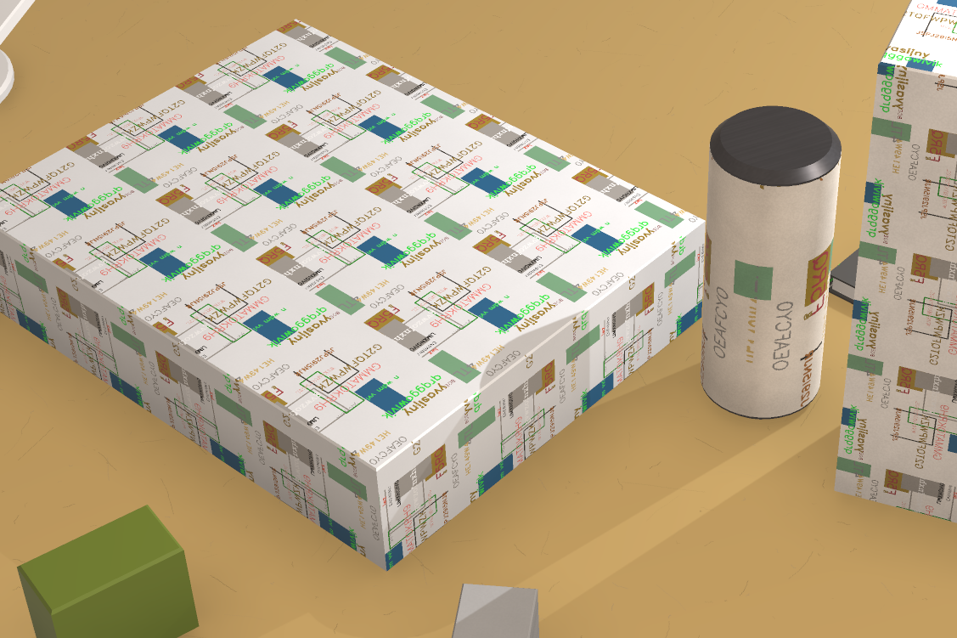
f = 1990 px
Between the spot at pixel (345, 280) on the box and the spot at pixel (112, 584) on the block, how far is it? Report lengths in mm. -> 177
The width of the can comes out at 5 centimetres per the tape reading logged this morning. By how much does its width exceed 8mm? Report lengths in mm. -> 42
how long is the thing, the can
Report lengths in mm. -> 133
